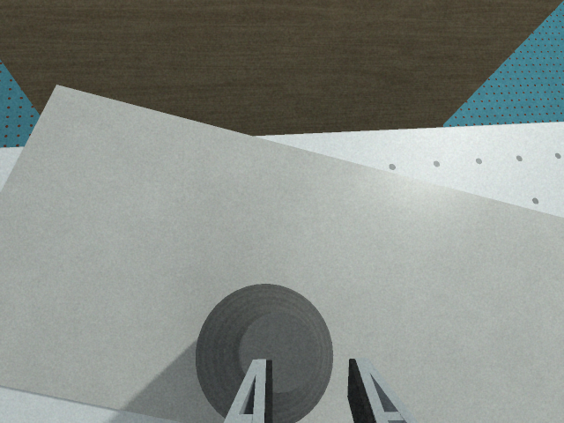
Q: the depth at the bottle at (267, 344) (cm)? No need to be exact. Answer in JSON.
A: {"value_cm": 16}
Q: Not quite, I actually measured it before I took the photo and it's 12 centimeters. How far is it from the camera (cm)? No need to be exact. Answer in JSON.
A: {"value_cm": 12}
